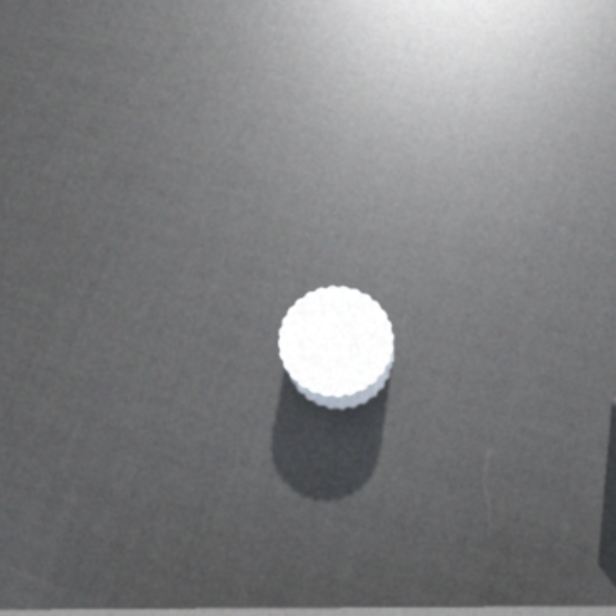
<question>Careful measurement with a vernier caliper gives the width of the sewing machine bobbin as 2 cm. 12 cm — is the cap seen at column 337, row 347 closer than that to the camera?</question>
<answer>nope</answer>
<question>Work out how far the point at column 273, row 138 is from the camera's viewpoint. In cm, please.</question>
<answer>18 cm</answer>
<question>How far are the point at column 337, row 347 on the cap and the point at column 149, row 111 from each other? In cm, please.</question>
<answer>8 cm</answer>
